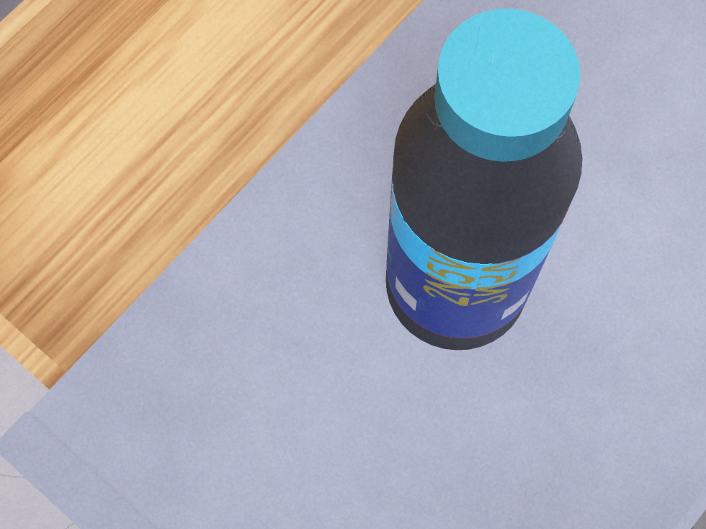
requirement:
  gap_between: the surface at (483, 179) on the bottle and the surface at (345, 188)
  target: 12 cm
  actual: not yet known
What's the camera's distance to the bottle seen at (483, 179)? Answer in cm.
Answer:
27.1 cm
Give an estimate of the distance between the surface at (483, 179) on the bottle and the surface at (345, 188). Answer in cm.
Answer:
13.5 cm
